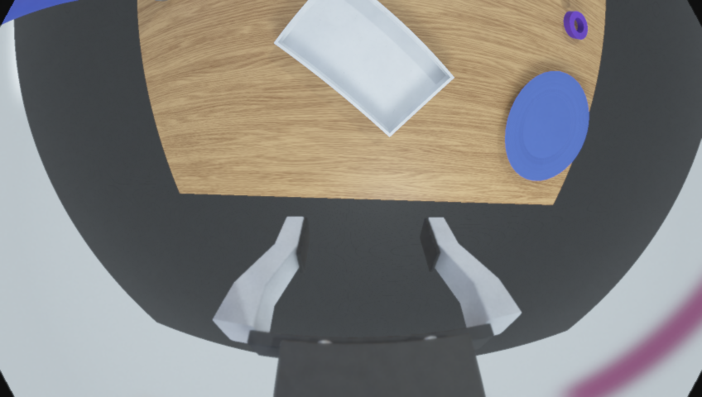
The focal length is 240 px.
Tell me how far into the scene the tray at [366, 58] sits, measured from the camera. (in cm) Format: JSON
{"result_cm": 34.7}

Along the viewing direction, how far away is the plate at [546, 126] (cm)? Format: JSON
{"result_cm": 37.9}

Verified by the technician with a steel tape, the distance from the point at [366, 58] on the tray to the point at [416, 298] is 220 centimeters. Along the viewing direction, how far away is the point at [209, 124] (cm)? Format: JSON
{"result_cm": 44.1}

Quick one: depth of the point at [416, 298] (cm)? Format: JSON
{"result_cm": 211.3}

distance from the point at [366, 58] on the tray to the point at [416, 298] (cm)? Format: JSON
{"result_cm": 220}

